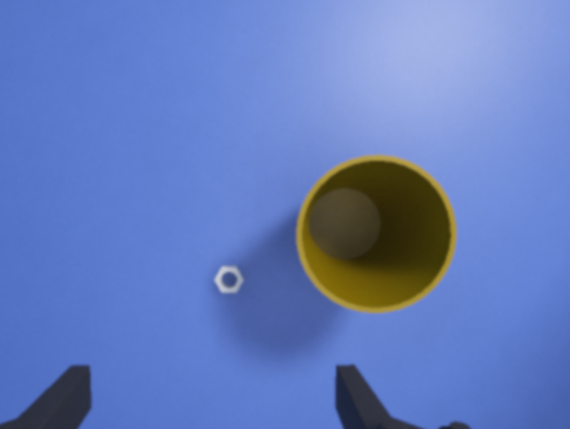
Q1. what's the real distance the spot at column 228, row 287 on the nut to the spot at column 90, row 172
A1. Around 14.1 centimetres.

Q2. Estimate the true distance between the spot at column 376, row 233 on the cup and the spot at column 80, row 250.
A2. Somewhere around 23 centimetres.

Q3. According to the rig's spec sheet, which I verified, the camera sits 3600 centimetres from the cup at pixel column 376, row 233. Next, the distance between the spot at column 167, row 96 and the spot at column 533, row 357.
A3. It comes to 34.5 centimetres.

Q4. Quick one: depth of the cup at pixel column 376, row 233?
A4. Roughly 36.3 centimetres. The 3600 centimetres figure must have the wrong number or unit.

